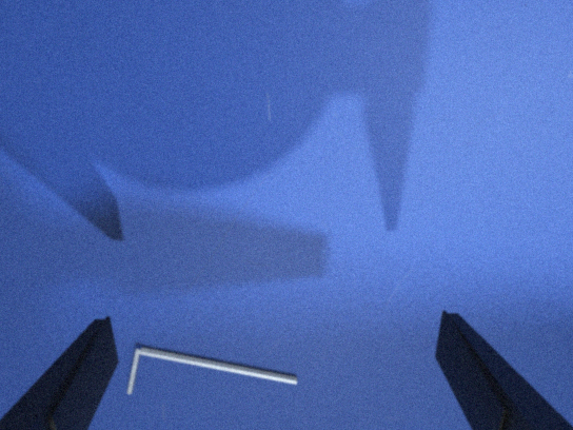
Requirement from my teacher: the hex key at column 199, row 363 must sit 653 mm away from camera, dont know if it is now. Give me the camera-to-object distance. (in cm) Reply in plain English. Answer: It's 16.8 centimetres away.
